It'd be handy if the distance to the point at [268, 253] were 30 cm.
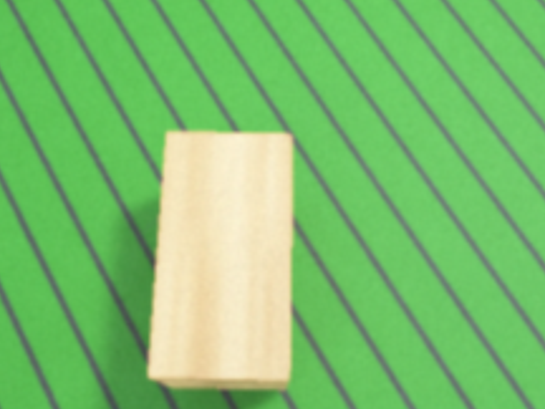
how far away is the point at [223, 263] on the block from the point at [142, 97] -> 7.4 cm.
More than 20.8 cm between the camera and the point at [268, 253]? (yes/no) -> No.
